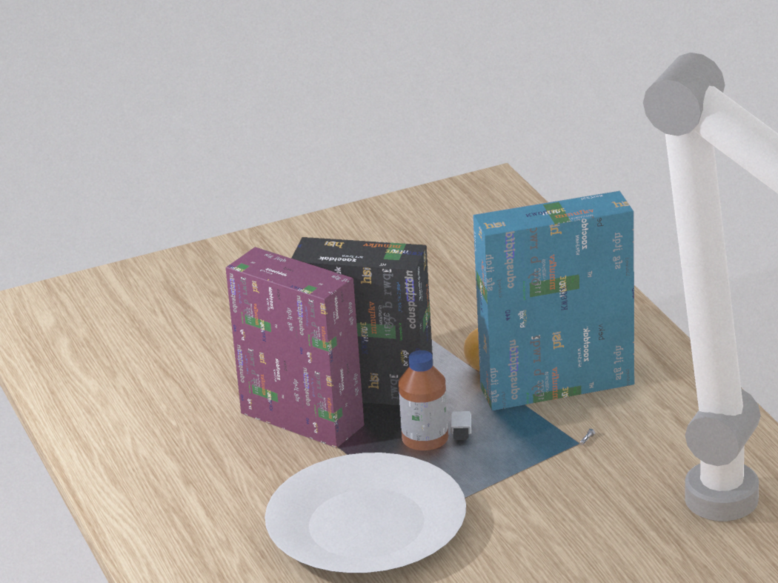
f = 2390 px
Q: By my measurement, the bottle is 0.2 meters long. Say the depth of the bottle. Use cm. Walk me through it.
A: Physical size: about 20.0 cm (given)
Edge pixels: (420, 350), (426, 449)
Apparent size = sqrt((426 - 420)^2 + (449 - 350)^2) = 99 px
Depth = focal length * physical size / apparent size = 2390 * 20.0 / 99 = 482.8 cm
